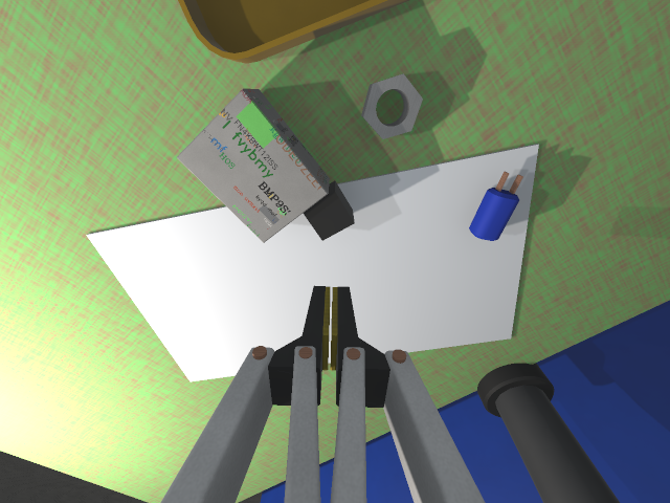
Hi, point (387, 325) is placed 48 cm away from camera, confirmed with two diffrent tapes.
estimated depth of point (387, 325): 48 cm
